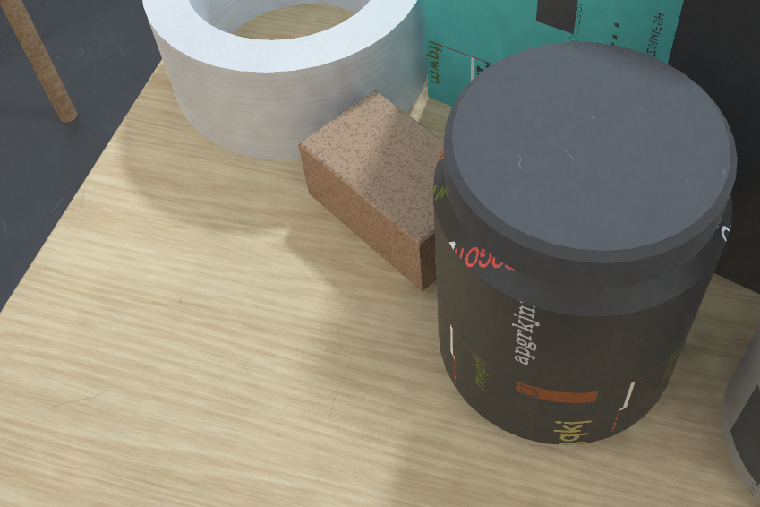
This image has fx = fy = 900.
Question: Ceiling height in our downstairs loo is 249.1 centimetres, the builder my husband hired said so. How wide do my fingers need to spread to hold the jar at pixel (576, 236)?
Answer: 7 centimetres.

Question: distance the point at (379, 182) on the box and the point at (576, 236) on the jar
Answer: 11.6 centimetres.

